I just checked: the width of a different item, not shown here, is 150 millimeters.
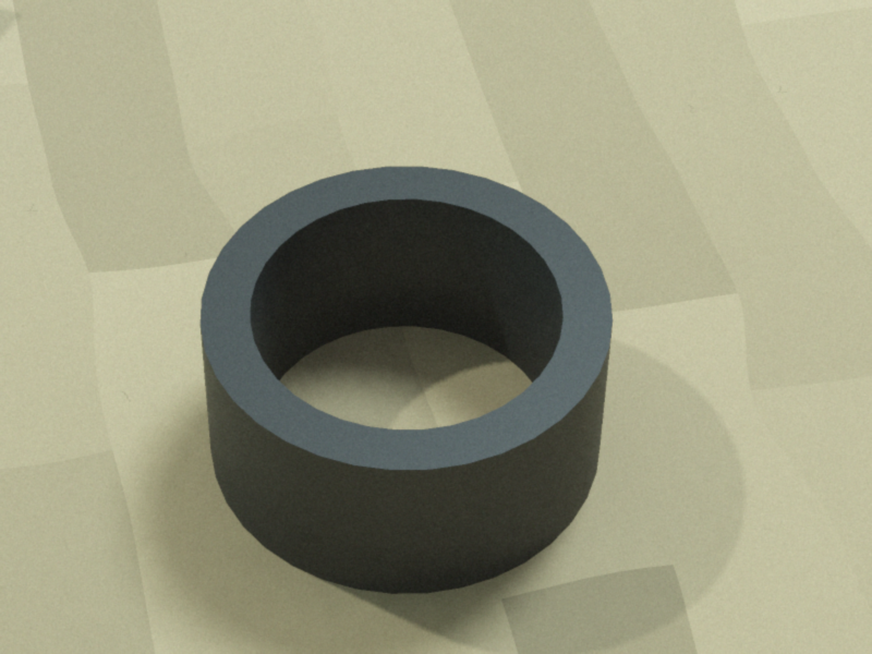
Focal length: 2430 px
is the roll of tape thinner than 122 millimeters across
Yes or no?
yes
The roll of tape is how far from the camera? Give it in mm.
637
